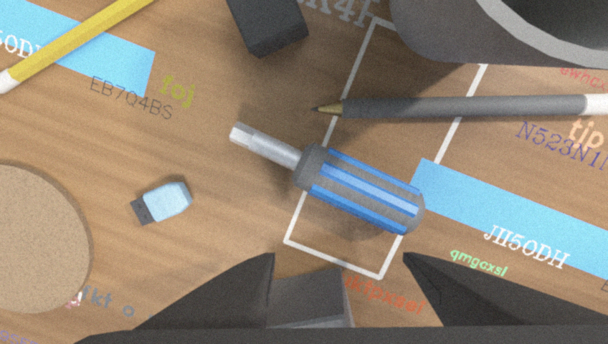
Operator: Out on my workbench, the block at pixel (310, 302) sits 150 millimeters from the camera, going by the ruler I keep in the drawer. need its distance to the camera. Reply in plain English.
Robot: The range from the camera to the block at pixel (310, 302) is 150 millimeters.
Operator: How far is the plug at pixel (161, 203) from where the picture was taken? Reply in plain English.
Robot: The camera depth at the plug at pixel (161, 203) is 166 millimeters.
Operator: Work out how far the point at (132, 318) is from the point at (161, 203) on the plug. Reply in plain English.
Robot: The direct distance between the point at (161, 203) on the plug and the point at (132, 318) works out to 79 millimeters.
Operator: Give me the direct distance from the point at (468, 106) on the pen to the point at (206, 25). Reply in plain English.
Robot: The distance from the point at (468, 106) on the pen to the point at (206, 25) is 125 millimeters.
